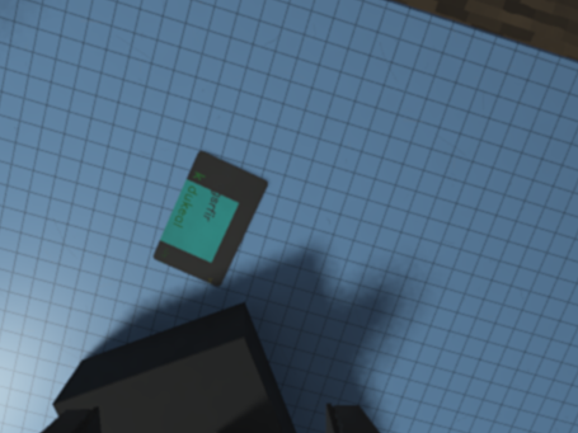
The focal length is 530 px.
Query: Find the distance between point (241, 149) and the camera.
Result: 0.367m
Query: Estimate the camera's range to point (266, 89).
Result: 0.361m
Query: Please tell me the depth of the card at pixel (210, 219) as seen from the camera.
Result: 0.373m
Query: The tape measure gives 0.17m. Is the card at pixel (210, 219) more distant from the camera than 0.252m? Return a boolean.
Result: false
